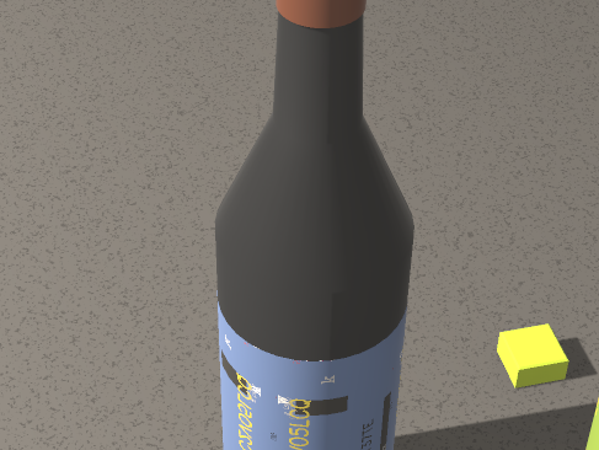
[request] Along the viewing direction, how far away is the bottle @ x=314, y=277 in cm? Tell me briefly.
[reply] Around 48.5 cm.
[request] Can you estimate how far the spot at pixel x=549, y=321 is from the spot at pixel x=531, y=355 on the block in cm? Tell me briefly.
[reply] Approximately 4.6 cm.
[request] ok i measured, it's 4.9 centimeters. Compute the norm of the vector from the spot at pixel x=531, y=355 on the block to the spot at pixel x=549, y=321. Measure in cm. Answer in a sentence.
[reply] I get 4.9 cm.
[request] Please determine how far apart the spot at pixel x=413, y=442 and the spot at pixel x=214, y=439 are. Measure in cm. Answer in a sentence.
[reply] I get 10.5 cm.
